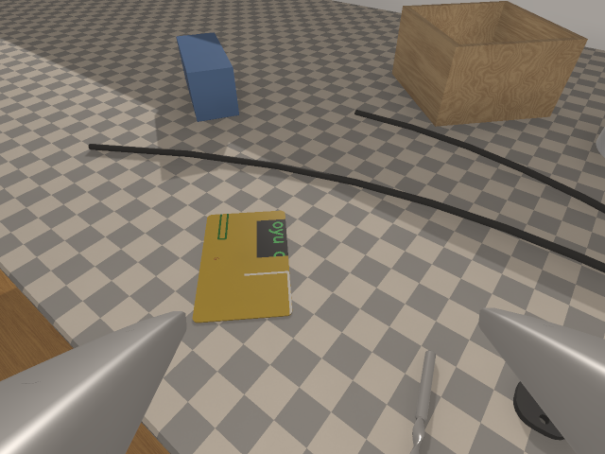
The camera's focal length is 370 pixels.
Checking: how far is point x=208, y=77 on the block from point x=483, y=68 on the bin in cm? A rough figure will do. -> I get 24 cm.
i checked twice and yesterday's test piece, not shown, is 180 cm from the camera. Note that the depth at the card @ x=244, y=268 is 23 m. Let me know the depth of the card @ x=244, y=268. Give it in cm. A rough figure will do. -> It looks closer to 23 cm, so I'd double-check that 23 m.
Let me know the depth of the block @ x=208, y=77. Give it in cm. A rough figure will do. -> That's 33 cm.
